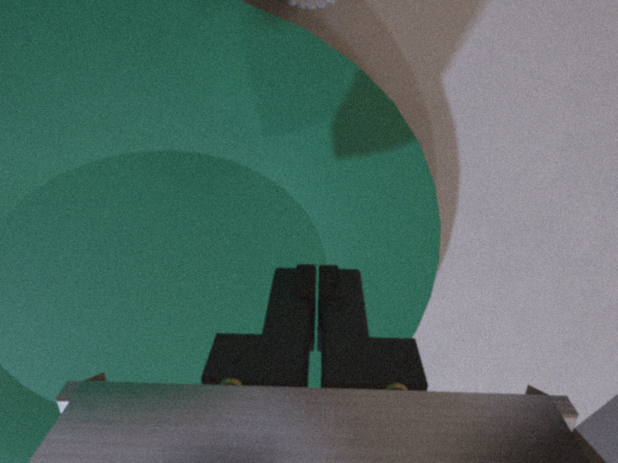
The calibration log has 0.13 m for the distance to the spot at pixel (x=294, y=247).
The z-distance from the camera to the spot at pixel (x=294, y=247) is 0.13 m.
